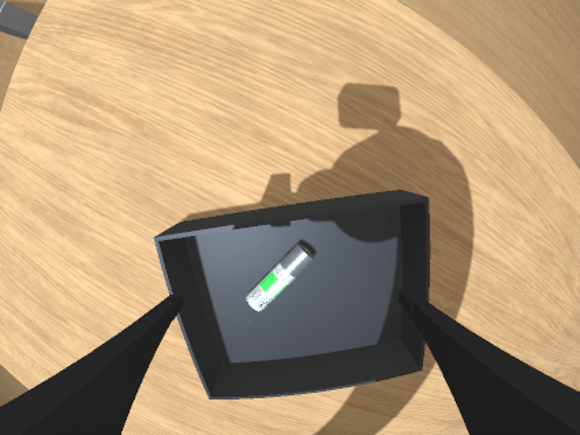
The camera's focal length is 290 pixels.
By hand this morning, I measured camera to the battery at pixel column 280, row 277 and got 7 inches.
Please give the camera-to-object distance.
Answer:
7 inches
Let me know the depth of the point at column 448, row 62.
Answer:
approx. 6.6 inches
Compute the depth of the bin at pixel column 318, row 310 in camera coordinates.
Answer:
approx. 7.8 inches
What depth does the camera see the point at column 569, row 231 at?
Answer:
approx. 7.6 inches
